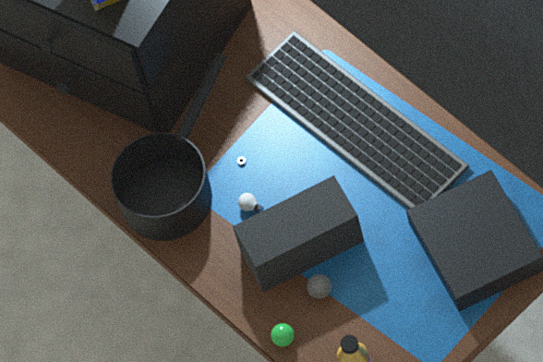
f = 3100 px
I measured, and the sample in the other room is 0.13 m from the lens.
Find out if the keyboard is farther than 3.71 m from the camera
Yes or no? yes
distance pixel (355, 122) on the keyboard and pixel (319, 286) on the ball 0.34 m
